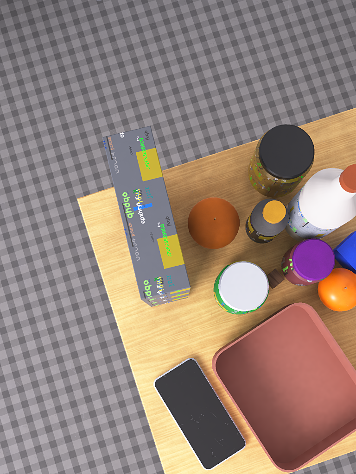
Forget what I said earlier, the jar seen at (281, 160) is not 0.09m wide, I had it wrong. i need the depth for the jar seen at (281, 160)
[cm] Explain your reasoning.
True span ≈ 8.1 cm
Edge pixels: (258, 142), (302, 178)
Apparent span = √((302 - 258)² + (178 - 142)²) = 57 px
Focal length ≈ 680 px
Depth = focal length × true span / apparent span = 680 × 8.1 / 57 = 96.6 cm
